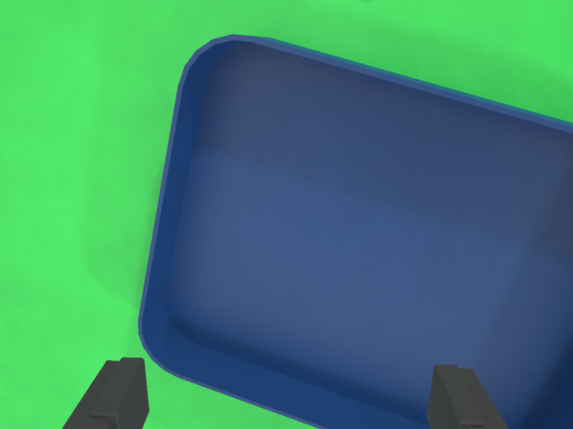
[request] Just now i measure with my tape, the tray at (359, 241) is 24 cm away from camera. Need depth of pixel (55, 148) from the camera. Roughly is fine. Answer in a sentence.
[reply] Pixel (55, 148) sits 26 cm from the camera.
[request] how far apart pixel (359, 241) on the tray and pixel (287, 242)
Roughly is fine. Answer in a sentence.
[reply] Measured in 3D, the distance from pixel (359, 241) on the tray to pixel (287, 242) is 4 cm.
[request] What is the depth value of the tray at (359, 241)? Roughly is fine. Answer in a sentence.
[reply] Measured from the camera, the tray at (359, 241) is 24 cm away.
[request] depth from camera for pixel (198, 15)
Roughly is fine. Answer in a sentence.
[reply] The distance between the lens and pixel (198, 15) is 22 cm.
